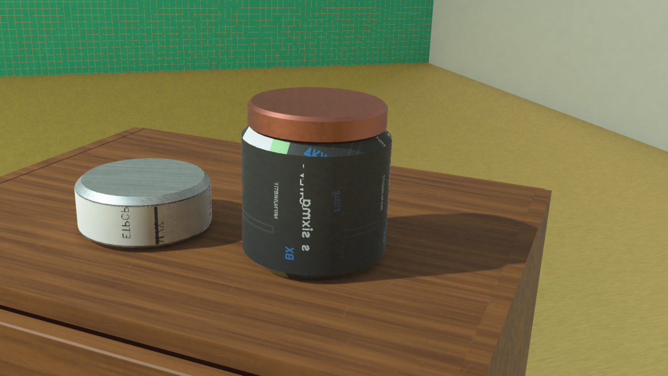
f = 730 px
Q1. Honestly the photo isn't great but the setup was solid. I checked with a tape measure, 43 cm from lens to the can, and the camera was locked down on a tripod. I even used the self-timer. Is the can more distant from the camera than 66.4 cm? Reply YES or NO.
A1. NO

